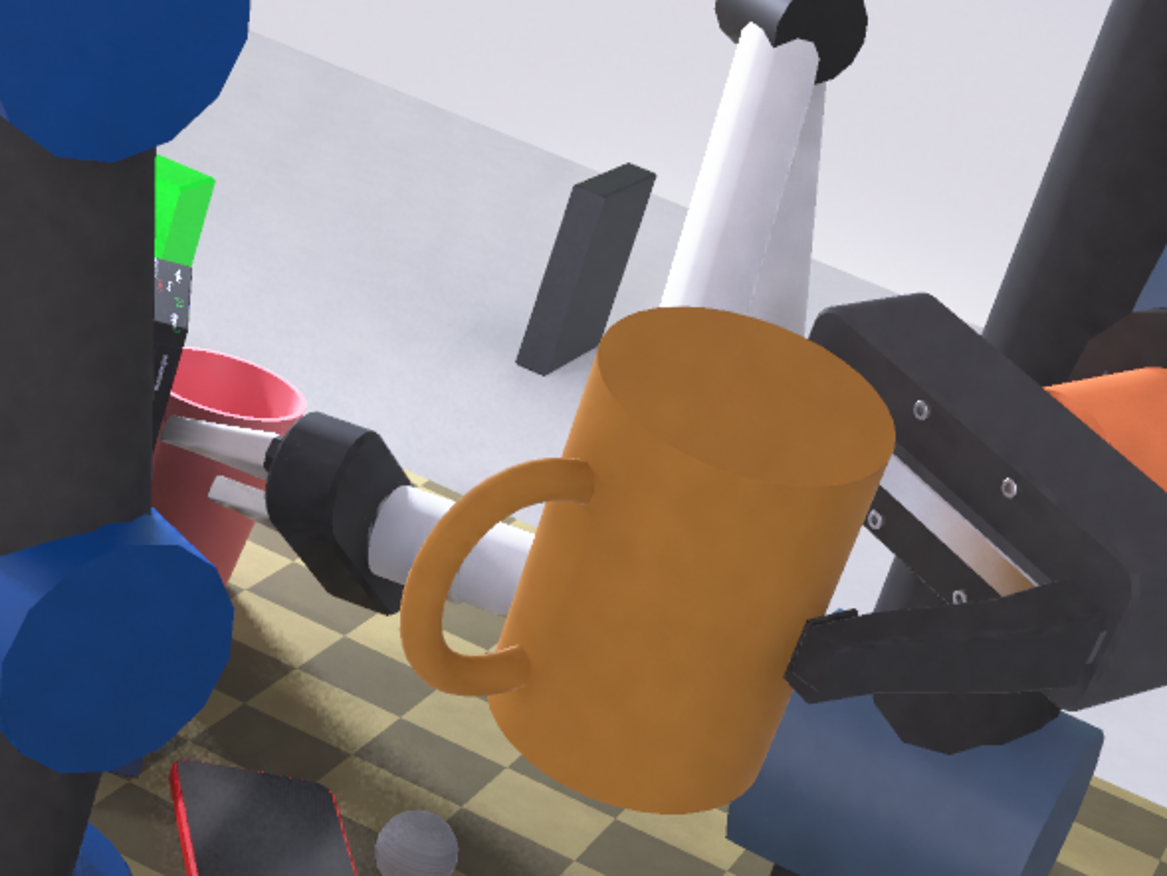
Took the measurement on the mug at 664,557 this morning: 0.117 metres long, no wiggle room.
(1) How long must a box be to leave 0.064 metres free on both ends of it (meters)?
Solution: It works out to 0.245 metres.
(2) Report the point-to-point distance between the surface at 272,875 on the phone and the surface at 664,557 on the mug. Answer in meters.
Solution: It comes to 0.622 metres.
